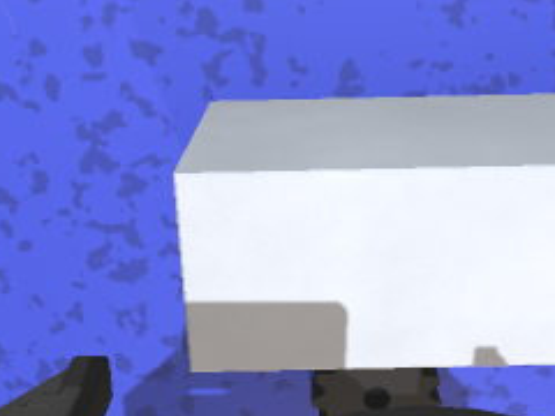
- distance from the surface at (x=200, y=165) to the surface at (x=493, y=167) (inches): 3.1
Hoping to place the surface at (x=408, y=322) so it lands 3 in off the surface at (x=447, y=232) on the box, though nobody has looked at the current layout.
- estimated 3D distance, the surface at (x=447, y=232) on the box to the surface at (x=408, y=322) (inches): 1.2
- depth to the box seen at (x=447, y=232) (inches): 8.2
